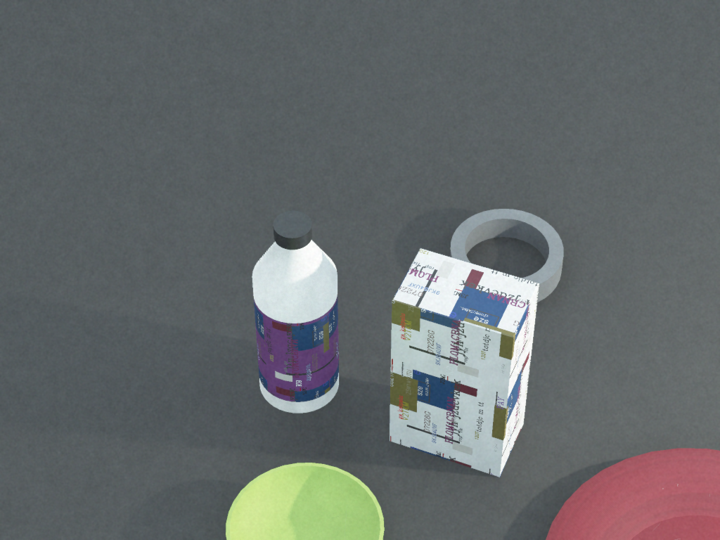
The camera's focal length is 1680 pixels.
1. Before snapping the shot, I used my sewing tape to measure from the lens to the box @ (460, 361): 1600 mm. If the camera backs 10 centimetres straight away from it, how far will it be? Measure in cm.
It works out to 170 centimetres.
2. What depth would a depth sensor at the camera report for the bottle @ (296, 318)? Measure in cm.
It's 165 centimetres away.
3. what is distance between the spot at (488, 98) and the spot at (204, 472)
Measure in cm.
It comes to 66 centimetres.
